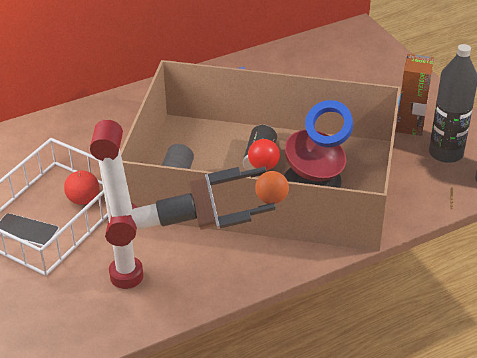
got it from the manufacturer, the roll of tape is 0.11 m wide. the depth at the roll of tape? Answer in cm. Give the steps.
True size = 11.0 cm (your figure)
Edges: (306, 131), (351, 116)
Size in the image = √((351 − 306)² + (131 − 116)²) = 47 px
Focal length ≈ 980 px
Depth = focal length × true size ÷ size in the image = 980 × 11.0 ÷ 47 = 229.4 cm
